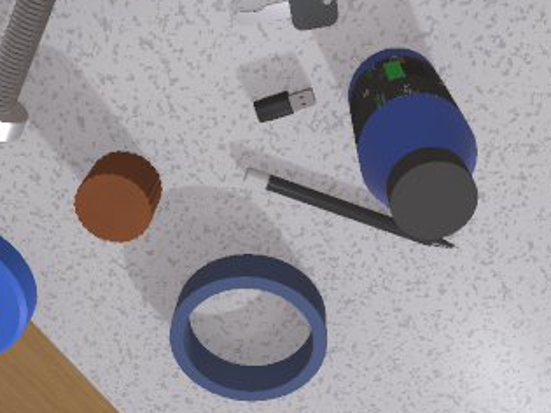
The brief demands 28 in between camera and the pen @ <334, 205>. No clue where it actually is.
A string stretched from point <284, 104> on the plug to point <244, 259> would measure 3.7 in.
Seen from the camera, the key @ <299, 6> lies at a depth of 12.4 in.
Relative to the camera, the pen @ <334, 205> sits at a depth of 14 in.
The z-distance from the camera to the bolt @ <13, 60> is 12.3 in.
